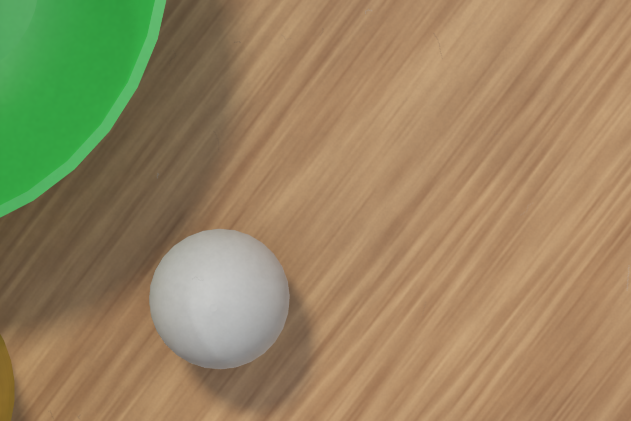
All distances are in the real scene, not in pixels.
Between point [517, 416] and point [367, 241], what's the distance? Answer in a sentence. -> The 3D distance between point [517, 416] and point [367, 241] comes to 7.6 cm.
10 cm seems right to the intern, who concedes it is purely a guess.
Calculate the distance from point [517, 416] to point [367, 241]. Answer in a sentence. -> The straight-line distance between point [517, 416] and point [367, 241] is 7.6 cm.
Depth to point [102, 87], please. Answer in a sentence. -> The distance from the camera to point [102, 87] is 31.9 cm.
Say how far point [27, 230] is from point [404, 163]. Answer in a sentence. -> Measured in 3D, the distance from point [27, 230] to point [404, 163] is 12.5 cm.
